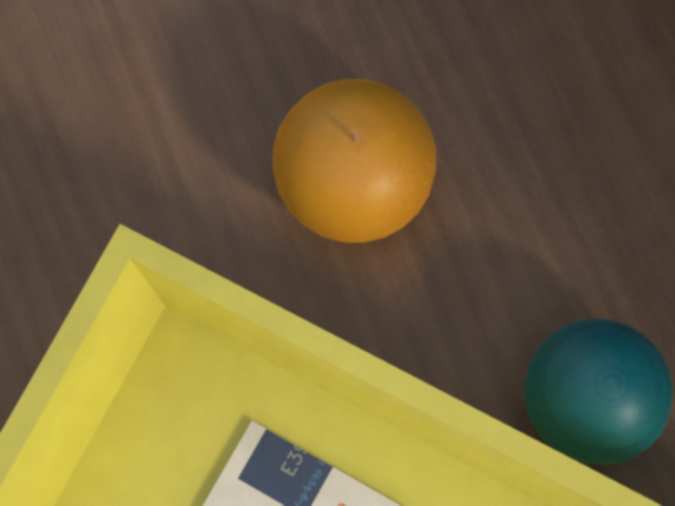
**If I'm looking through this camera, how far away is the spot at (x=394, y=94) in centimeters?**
That's 64.1 centimeters.

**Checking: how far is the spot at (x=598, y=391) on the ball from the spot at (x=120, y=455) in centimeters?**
22.6 centimeters or so.

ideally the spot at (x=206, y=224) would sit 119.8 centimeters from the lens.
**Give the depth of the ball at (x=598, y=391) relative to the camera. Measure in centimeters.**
I'd say 60.4 centimeters.

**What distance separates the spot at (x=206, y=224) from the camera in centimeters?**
About 68.6 centimeters from the camera.

